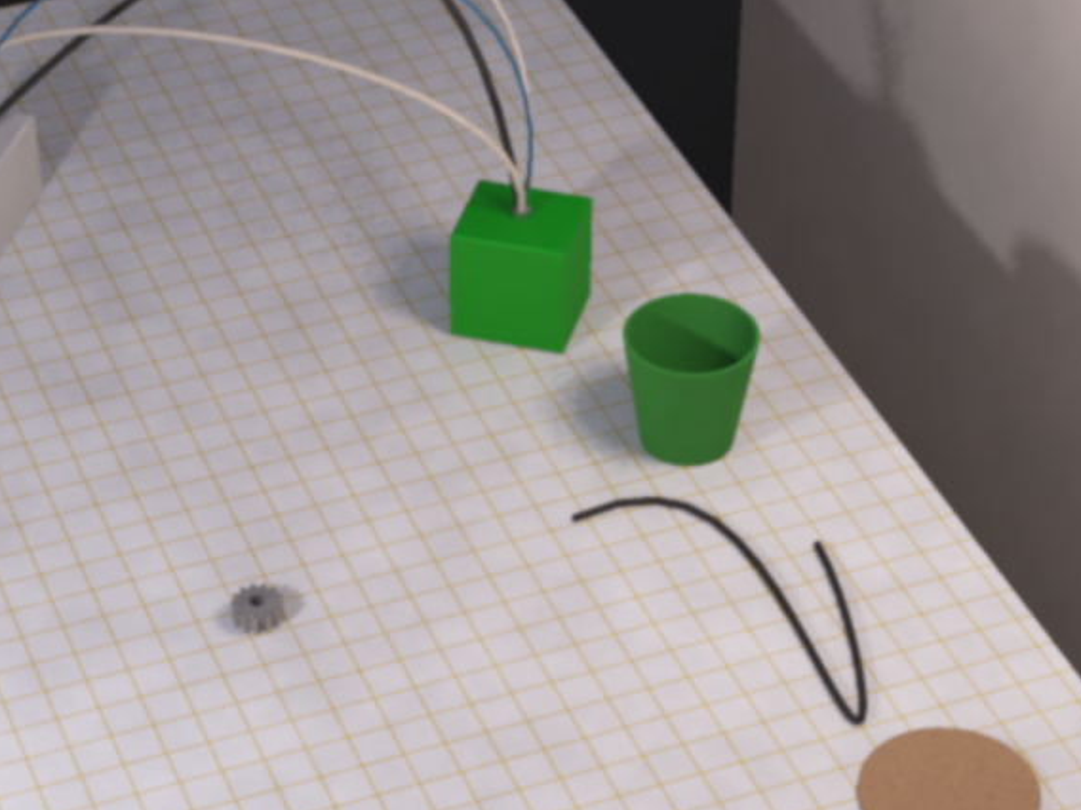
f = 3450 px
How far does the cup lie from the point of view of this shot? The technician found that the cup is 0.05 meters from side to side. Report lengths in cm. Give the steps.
Actual size: about 5.0 cm, as given
Opposite edges: (627, 364), (744, 393)
Apparent size = sqrt((744 - 627)^2 + (393 - 364)^2) = 121 px
Depth = focal length * actual size / apparent size = 3450 * 5.0 / 121 = 142.6 cm
